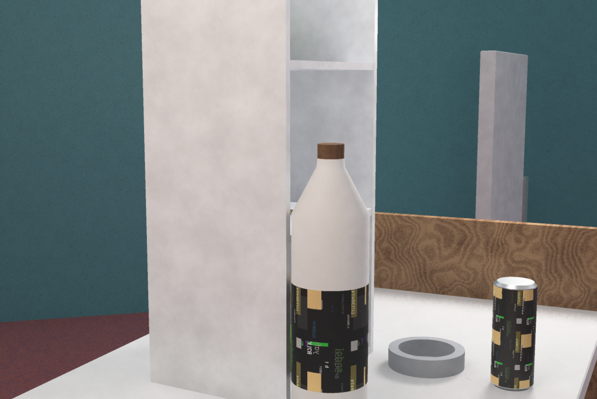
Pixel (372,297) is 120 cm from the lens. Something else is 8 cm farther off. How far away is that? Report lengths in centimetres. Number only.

128

